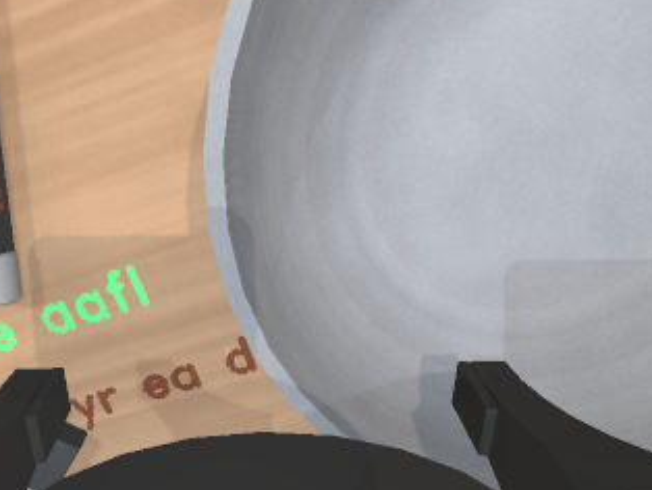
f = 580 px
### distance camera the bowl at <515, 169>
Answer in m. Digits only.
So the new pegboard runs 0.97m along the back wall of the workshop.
0.13

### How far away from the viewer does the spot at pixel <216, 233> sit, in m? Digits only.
0.09

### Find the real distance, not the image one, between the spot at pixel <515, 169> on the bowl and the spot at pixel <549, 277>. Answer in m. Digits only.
0.03

